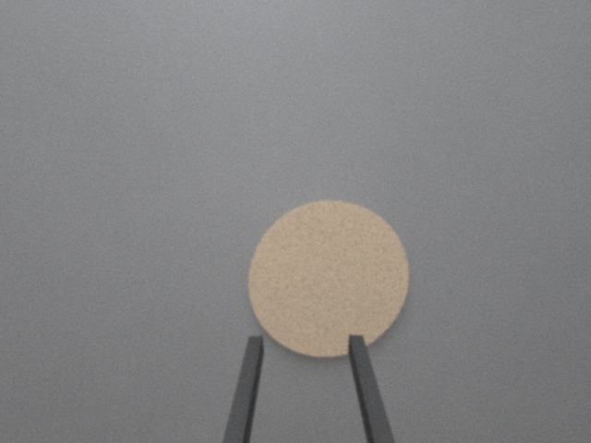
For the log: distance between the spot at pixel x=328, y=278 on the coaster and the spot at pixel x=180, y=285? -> ~0.084 m
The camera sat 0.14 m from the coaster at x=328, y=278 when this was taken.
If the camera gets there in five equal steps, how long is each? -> That would be 0.028 m.
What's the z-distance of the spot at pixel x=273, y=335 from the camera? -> 0.142 m.
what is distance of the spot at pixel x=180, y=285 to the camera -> That's 0.138 m.
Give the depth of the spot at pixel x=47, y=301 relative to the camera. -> The camera is 0.133 m from the spot at pixel x=47, y=301.
